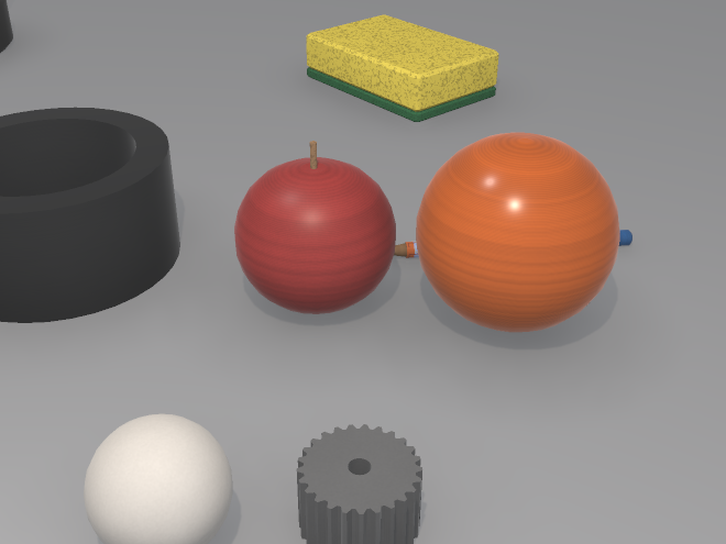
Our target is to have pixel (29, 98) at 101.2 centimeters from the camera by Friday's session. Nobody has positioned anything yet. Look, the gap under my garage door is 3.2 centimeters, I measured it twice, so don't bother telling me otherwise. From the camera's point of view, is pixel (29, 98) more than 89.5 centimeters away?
no

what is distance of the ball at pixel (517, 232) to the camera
29.5 centimeters

